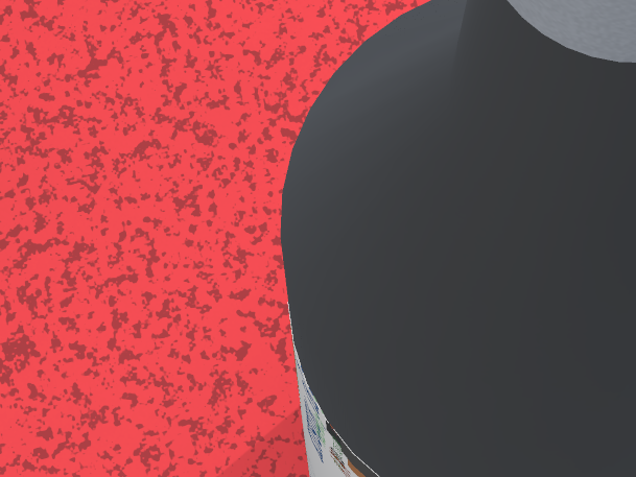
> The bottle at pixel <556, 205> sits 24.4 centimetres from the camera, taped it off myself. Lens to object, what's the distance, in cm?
24.4 centimetres
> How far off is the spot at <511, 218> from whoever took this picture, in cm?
25.1 centimetres
